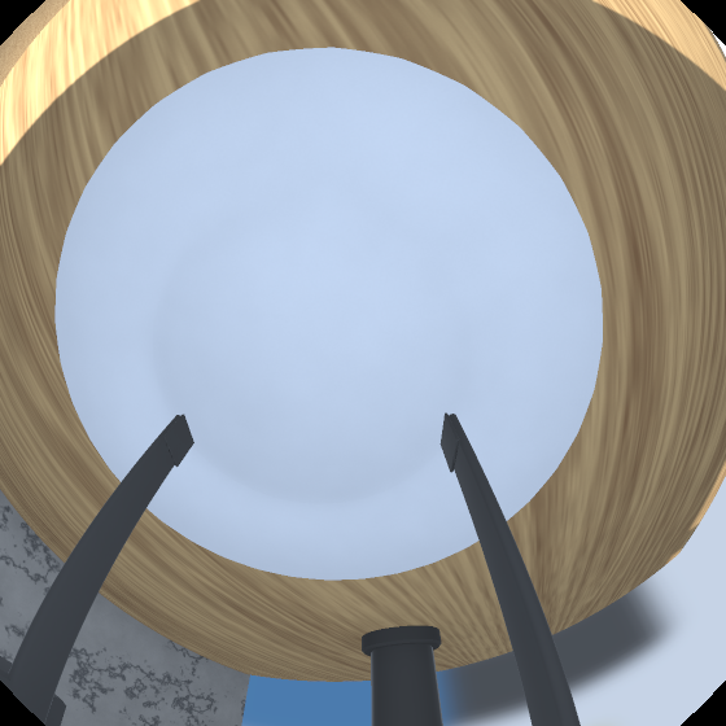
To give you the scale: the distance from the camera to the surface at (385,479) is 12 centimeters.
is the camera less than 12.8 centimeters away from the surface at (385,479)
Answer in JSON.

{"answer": true}

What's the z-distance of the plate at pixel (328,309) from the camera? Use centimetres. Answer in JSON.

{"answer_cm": 9.3}

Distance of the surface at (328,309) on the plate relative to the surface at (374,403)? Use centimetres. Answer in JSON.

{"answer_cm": 3.7}

